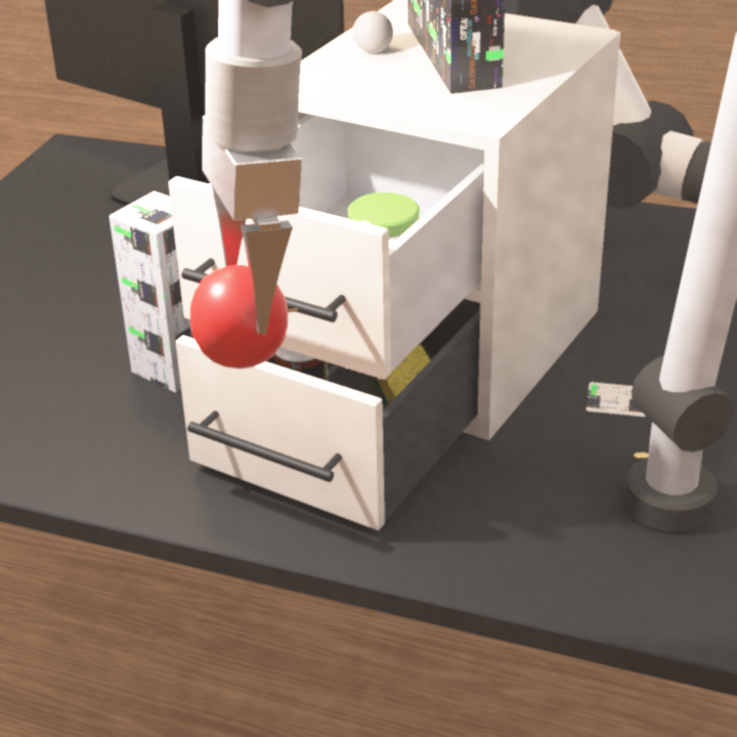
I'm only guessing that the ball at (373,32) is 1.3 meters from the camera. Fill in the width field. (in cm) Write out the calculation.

Depth ≈ 143.5 cm
Edges: (353, 32), (392, 32)
Span in pixels = 392 − 353 = 39 px
Focal length ≈ 1380 px
Real span = depth × span in pixels ÷ focal length = 143.5 × 39 ÷ 1380 = 4.1 cm
